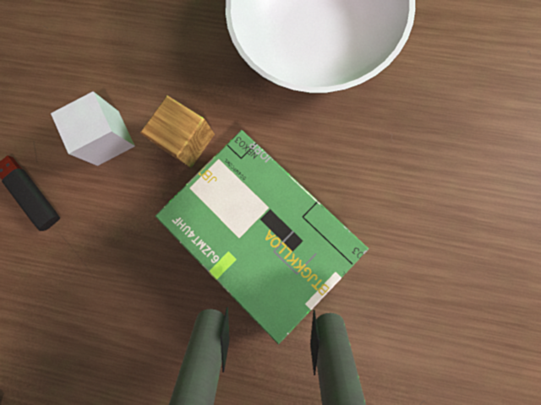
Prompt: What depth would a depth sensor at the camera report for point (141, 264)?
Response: about 193 mm

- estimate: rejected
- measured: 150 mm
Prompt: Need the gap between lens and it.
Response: 150 mm

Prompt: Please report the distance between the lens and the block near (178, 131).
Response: about 136 mm

